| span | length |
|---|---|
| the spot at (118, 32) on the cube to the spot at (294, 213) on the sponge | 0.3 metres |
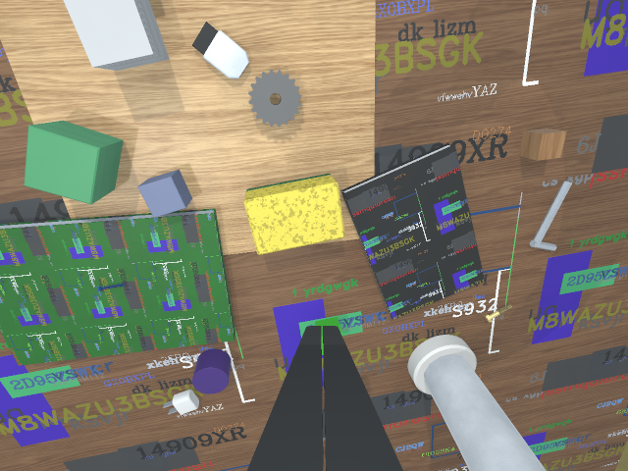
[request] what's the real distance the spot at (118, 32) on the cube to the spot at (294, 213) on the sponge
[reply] Based on your figure, 0.3 metres.
